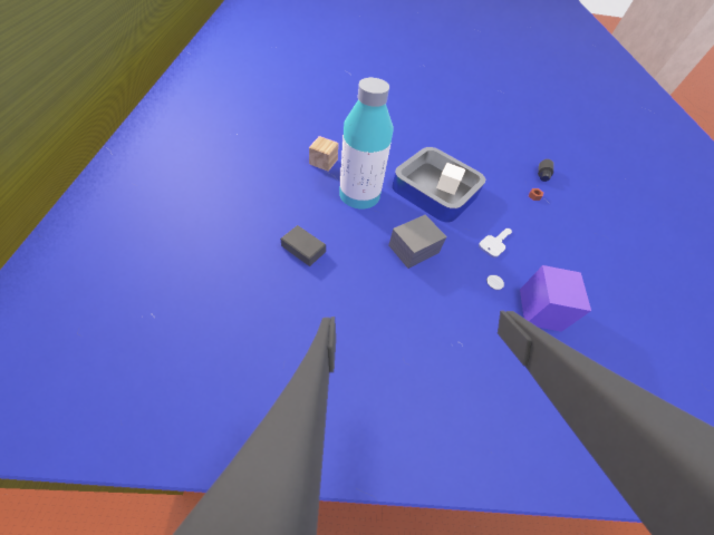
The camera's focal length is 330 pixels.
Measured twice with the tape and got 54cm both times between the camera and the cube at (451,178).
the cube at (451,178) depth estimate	54cm.
